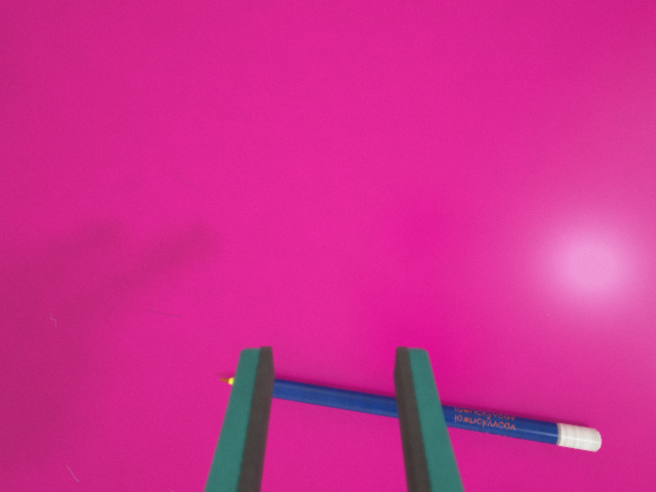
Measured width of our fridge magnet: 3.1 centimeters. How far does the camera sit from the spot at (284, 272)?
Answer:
19.1 centimeters.
